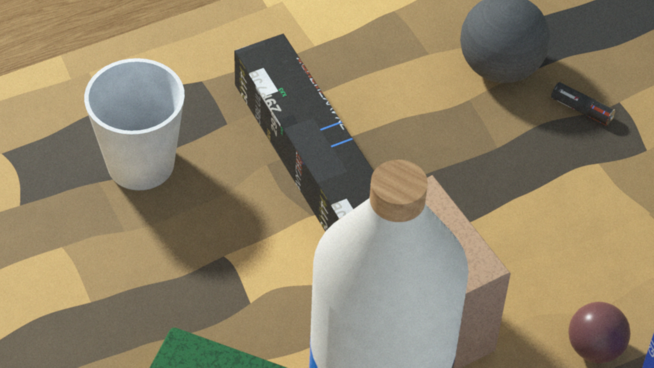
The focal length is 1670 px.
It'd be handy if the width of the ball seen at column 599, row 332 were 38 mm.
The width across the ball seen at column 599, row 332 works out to 42 mm.
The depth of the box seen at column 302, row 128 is 1258 mm.
